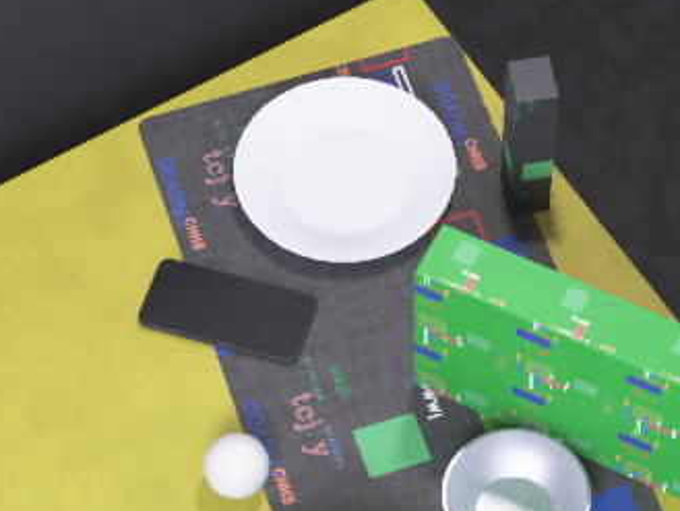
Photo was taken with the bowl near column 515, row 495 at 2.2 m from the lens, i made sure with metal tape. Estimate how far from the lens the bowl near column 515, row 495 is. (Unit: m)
2.2
